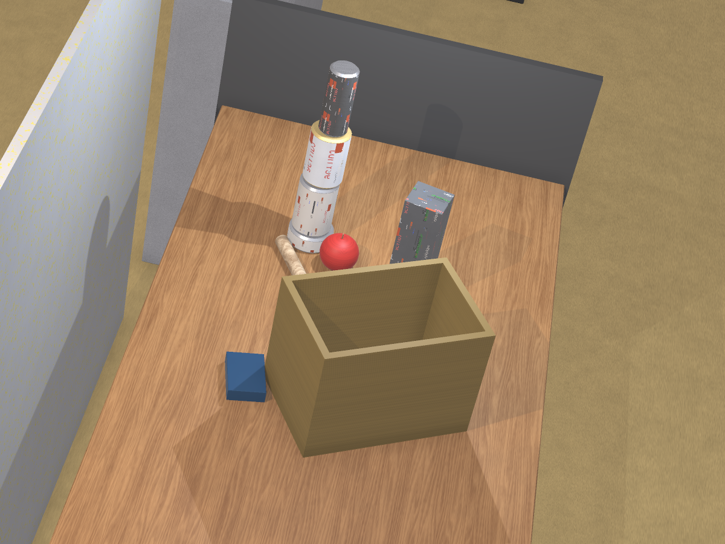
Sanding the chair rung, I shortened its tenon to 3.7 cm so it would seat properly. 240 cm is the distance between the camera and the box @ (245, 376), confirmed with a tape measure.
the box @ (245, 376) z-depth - 240 cm.
